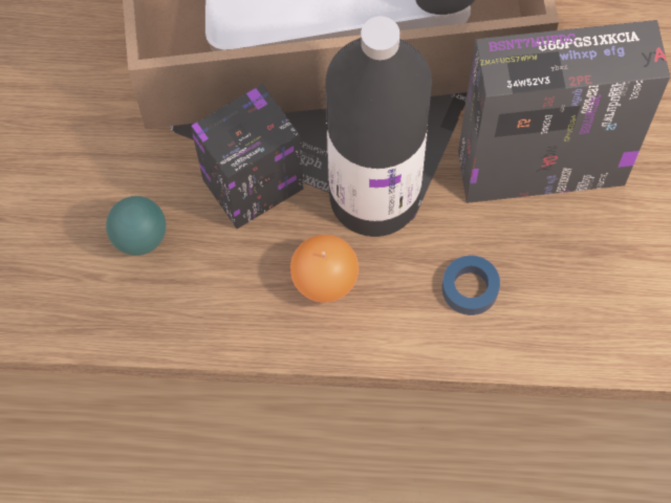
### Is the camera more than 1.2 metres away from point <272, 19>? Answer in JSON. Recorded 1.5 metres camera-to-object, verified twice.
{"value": true}

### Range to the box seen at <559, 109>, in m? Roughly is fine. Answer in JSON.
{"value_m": 1.3}

